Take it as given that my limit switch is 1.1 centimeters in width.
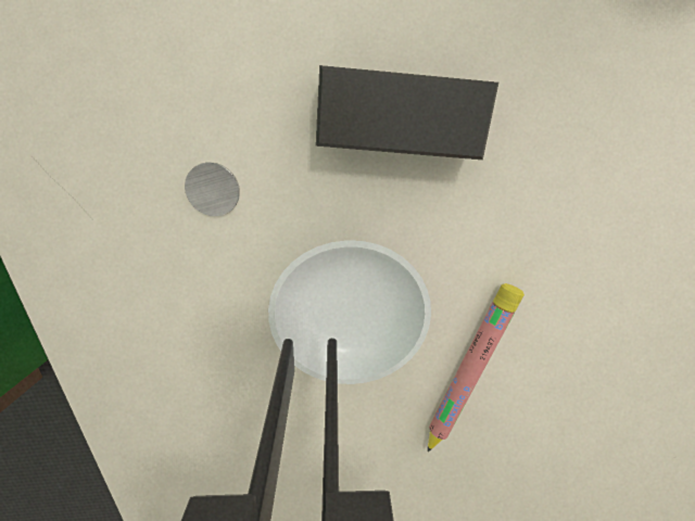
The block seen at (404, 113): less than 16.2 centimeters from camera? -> yep
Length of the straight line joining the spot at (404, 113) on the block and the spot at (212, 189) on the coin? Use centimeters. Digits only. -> 9.2
